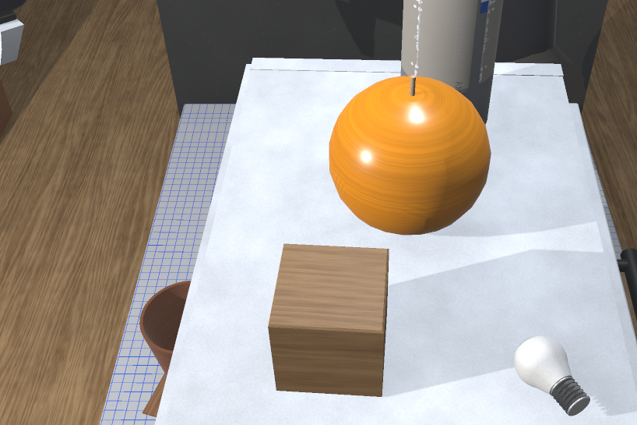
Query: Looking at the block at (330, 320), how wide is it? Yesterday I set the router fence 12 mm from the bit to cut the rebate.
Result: 47 mm
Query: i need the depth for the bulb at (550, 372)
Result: 339 mm
